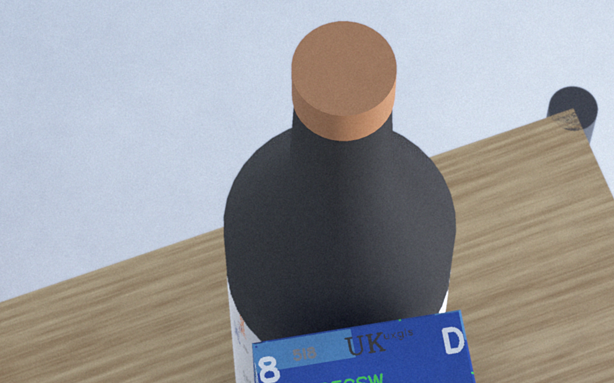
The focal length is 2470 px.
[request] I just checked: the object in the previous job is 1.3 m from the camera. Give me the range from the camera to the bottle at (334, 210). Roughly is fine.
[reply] Estimated at 0.75 m.
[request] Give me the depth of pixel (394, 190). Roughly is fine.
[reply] The camera is 0.76 m from pixel (394, 190).
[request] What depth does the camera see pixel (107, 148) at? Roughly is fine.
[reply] The camera is 1.51 m from pixel (107, 148).
